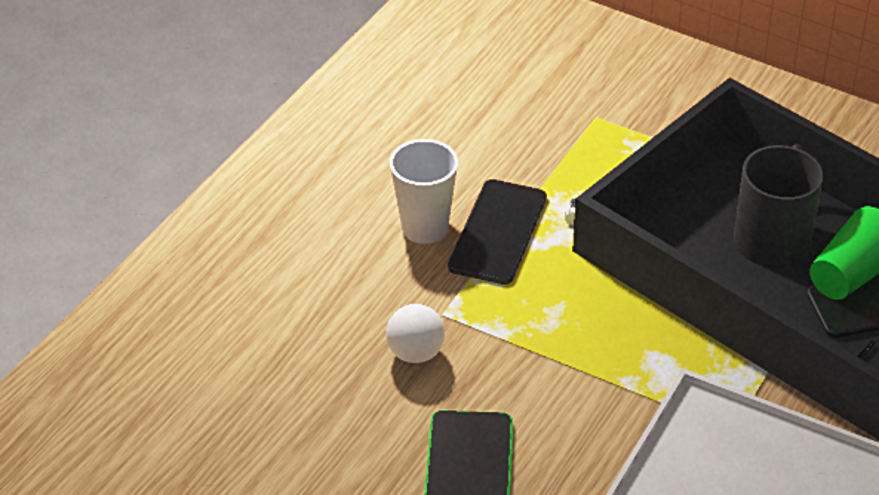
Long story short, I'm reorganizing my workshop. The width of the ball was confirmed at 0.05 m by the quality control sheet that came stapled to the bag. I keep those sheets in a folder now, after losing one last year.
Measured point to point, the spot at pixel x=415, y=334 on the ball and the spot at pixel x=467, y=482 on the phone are 0.15 m apart.
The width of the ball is 0.05 m.
